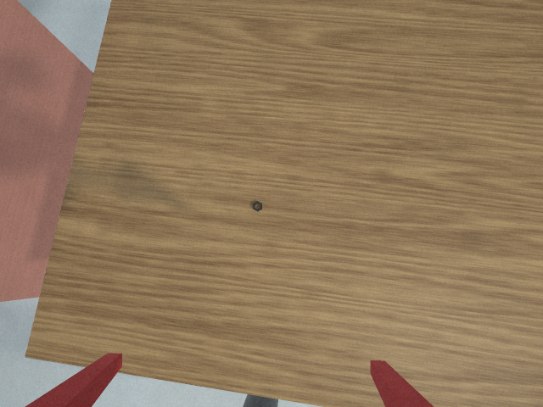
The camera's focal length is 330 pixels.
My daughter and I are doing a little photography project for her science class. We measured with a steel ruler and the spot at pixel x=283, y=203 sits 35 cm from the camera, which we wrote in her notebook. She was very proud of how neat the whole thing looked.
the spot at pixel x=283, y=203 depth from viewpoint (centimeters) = 35
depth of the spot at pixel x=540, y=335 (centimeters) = 31
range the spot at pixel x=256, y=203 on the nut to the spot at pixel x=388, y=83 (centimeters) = 20
